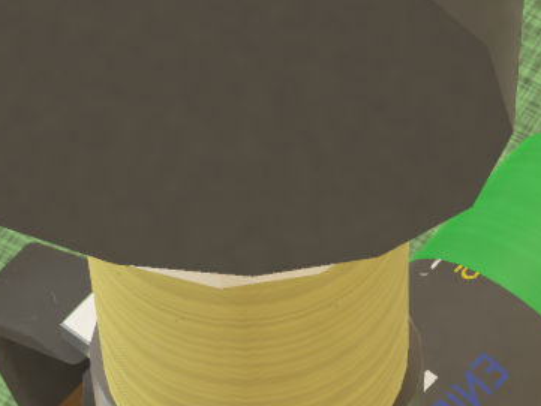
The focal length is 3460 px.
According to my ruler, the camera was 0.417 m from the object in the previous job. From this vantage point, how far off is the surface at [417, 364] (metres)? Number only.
0.6
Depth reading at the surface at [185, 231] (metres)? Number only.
0.478
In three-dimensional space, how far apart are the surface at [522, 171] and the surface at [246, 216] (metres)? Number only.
0.254
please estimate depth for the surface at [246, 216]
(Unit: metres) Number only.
0.473
